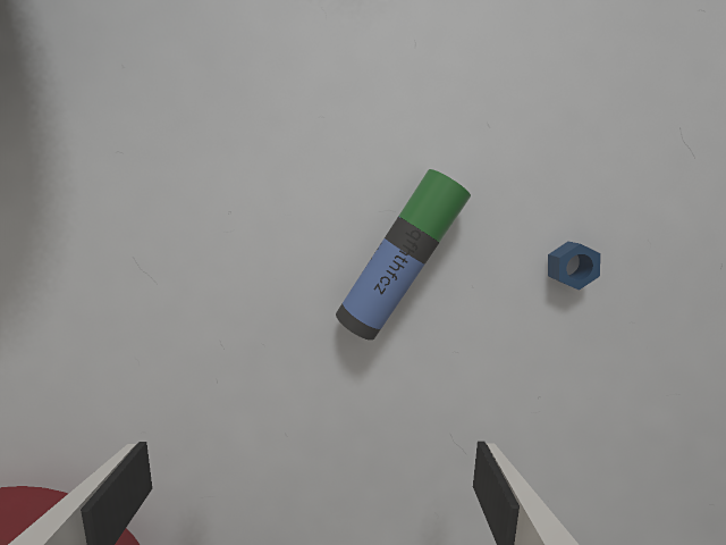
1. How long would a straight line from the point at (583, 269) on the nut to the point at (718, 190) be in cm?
about 6.2 centimeters
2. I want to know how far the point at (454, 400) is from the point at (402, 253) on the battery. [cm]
about 7.6 centimeters
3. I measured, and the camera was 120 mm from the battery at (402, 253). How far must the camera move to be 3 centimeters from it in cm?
9 centimeters
